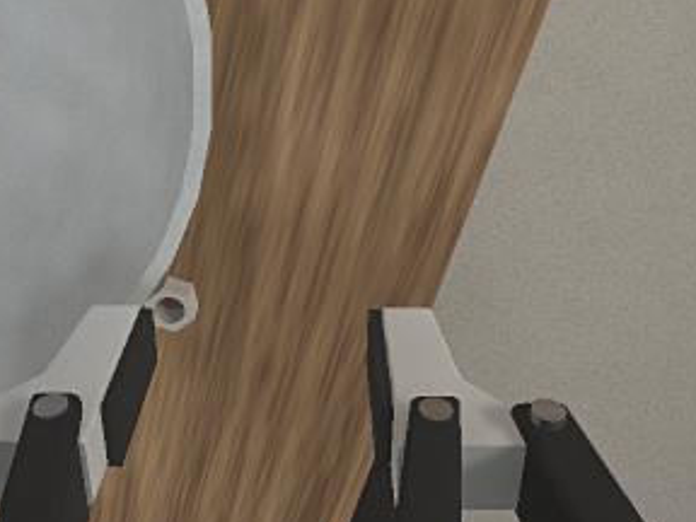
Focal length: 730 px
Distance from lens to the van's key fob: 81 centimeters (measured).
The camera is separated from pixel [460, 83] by 18.2 centimeters.
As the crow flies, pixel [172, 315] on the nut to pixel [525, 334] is 86.2 centimeters.
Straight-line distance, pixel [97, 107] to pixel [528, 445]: 12.3 centimeters.
